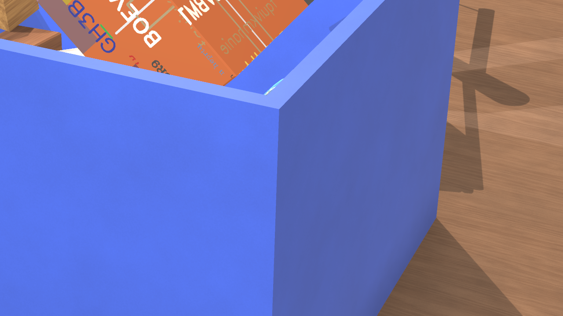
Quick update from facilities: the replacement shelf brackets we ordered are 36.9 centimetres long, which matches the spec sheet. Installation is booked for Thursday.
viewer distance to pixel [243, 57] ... 61.4 centimetres
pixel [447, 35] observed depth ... 77.9 centimetres
